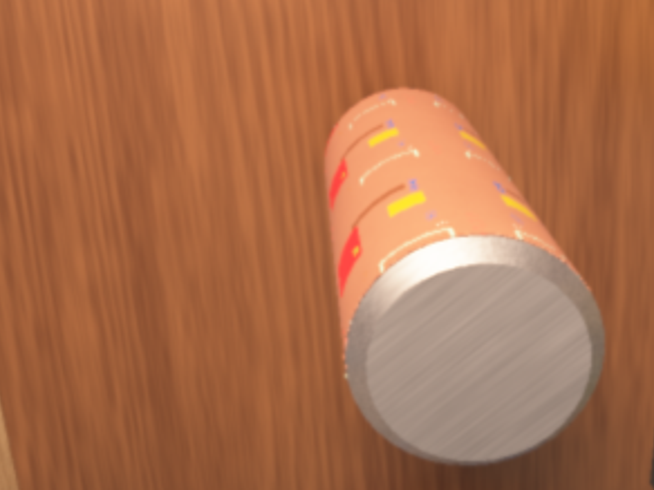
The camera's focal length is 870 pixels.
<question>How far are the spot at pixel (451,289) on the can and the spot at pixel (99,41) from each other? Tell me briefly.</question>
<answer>Estimated: 16.6 centimeters.</answer>
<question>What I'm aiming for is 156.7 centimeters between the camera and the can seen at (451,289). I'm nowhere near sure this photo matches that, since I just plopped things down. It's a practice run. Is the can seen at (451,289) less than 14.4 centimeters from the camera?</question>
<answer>No</answer>
